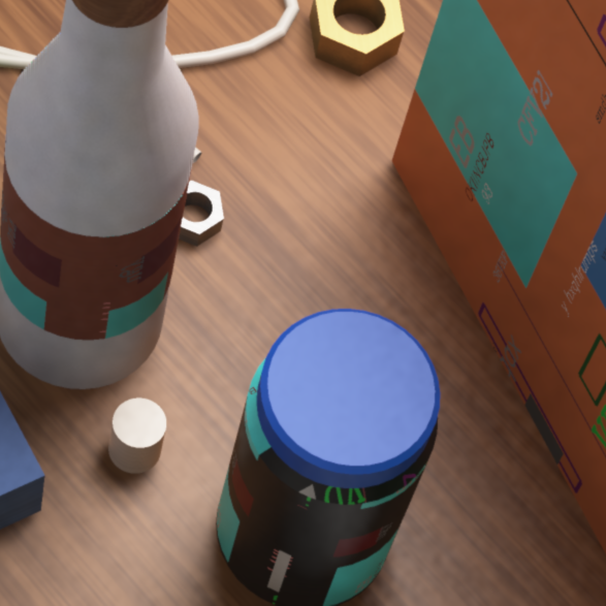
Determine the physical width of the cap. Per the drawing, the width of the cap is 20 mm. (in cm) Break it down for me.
True size = 2.0 cm (from the question)
Answer: 2.0 cm
